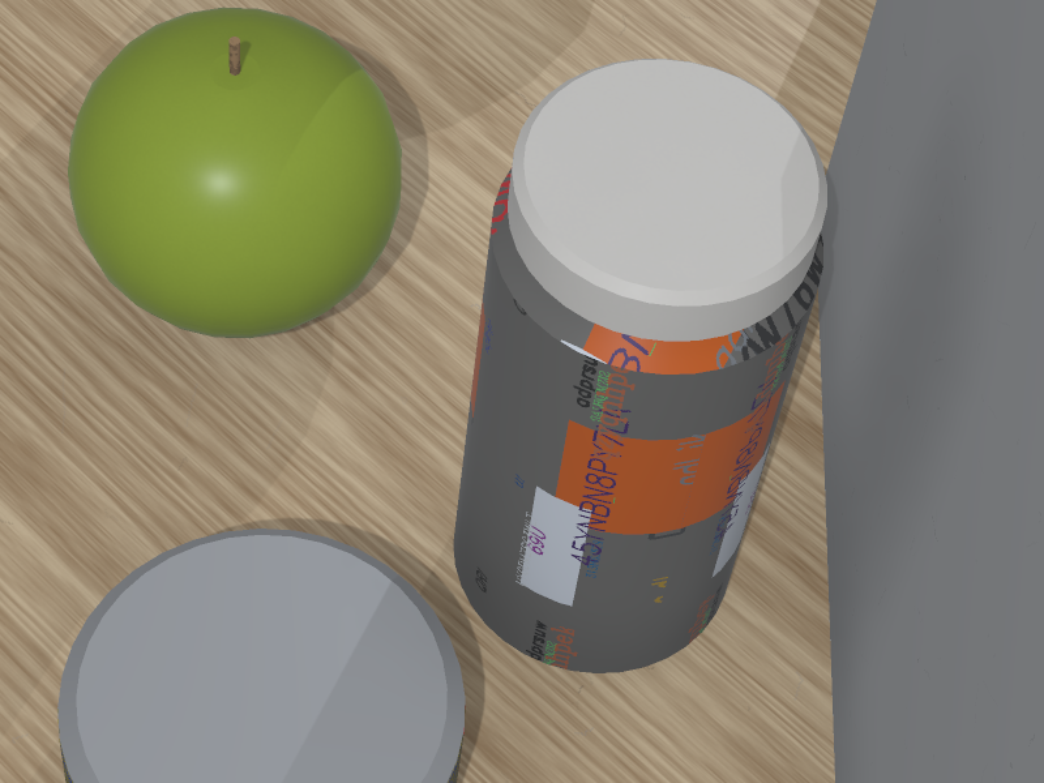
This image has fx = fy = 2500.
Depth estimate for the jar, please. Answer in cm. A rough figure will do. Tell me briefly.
About 46 cm from the camera.
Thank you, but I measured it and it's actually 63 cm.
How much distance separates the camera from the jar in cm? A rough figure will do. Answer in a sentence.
It's 63 cm away.
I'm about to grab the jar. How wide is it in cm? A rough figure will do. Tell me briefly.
9 cm
